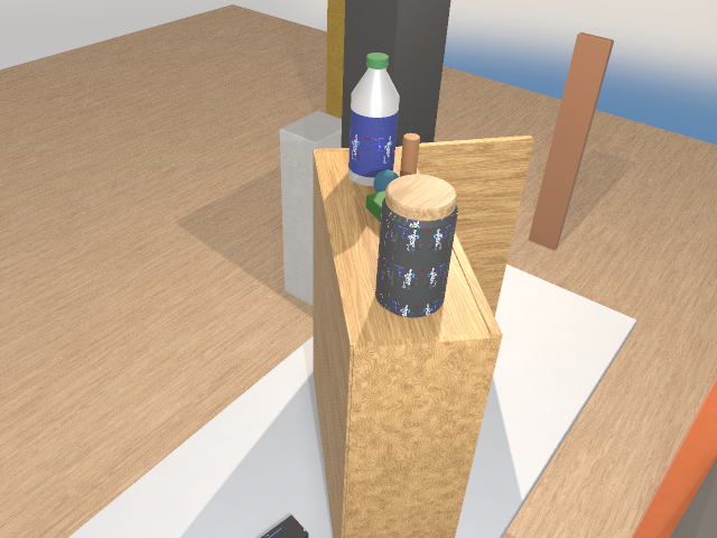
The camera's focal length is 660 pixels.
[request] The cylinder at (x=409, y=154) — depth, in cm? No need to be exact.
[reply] 98 centimetres
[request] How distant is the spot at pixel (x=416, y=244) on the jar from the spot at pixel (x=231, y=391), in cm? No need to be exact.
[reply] 193 centimetres
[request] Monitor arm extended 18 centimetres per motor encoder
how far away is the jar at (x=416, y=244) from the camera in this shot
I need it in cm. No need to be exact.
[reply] 70 centimetres
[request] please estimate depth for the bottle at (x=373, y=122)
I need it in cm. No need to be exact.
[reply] 94 centimetres
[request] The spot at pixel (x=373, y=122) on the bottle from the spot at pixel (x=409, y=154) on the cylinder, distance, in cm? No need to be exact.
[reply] 7 centimetres
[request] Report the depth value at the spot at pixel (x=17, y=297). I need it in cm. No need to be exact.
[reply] 286 centimetres
